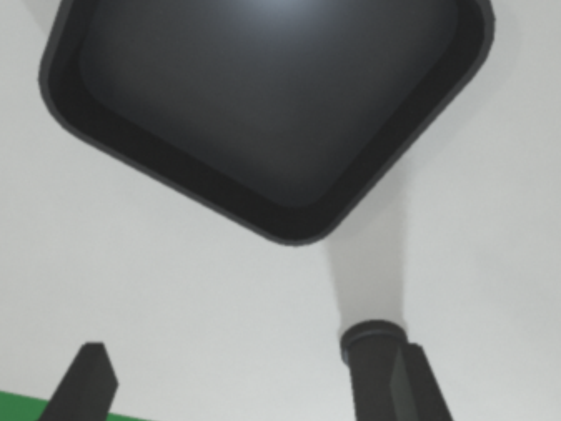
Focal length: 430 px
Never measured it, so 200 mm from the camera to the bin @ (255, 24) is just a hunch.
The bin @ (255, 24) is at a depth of 352 mm.
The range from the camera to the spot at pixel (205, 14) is 349 mm.
